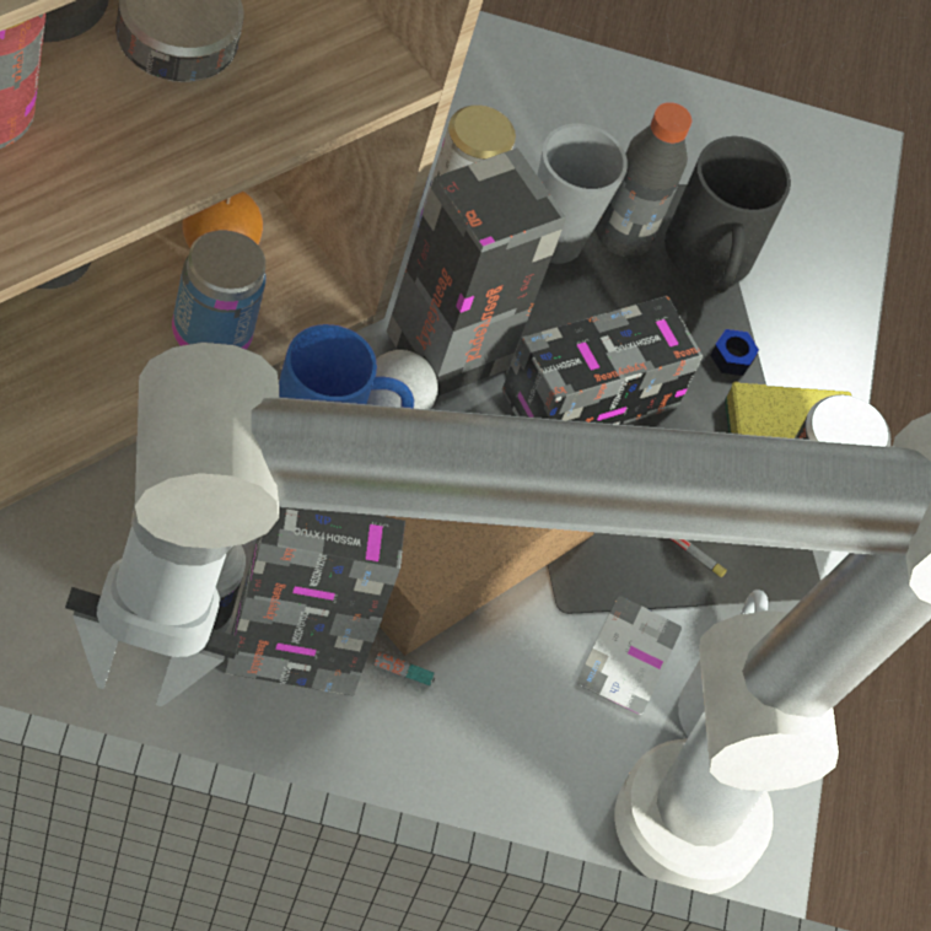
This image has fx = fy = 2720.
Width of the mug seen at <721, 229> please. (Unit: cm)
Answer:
It's about 8 cm across.
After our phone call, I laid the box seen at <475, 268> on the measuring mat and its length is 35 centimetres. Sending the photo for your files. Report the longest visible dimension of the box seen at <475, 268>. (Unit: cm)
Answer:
No need to estimate: it's 35 cm.
